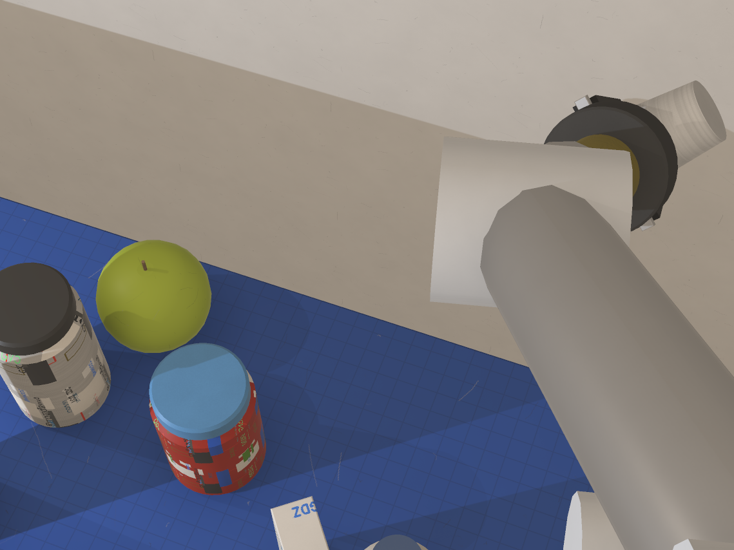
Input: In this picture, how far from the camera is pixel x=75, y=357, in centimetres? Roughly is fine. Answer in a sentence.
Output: Along the camera's viewing axis, pixel x=75, y=357 is 83 centimetres out.
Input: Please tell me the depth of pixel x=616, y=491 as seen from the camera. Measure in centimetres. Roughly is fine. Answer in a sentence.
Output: The camera sees pixel x=616, y=491 at a depth of 44 centimetres.
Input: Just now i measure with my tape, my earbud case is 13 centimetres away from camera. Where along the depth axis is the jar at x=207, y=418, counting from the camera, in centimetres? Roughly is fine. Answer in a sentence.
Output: The jar at x=207, y=418 is at a depth of 79 centimetres.
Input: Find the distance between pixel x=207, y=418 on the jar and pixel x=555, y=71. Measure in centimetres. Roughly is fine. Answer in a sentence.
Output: The segment joining pixel x=207, y=418 on the jar and pixel x=555, y=71 has a length of 53 centimetres.
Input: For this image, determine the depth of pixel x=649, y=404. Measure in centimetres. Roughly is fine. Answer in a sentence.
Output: Pixel x=649, y=404 has a depth from the camera of 45 centimetres.
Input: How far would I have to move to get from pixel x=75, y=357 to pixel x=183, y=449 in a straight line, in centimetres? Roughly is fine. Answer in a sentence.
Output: As the crow flies, pixel x=75, y=357 to pixel x=183, y=449 is 10 centimetres.
